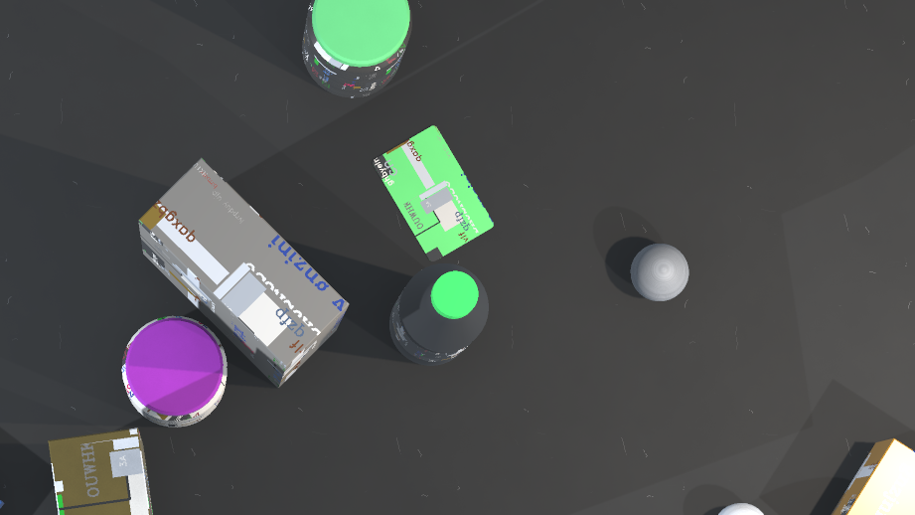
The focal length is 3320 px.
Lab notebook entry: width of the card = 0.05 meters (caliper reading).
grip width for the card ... 0.05 meters
